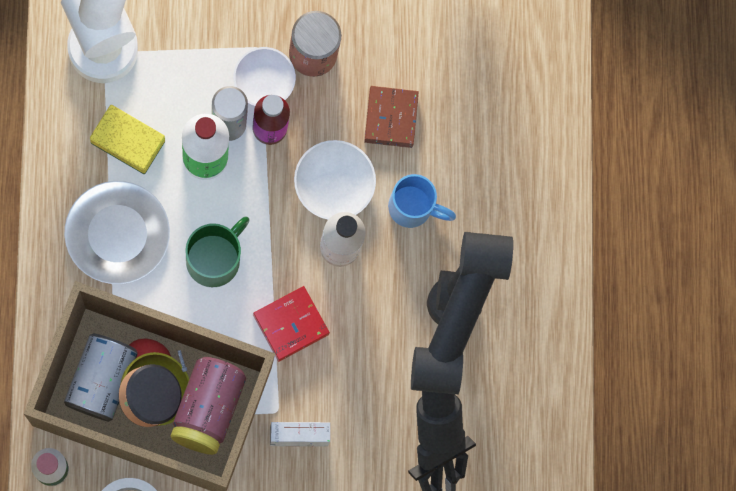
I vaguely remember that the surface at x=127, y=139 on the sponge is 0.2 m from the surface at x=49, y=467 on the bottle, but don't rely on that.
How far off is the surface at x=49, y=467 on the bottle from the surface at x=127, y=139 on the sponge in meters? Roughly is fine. 0.5
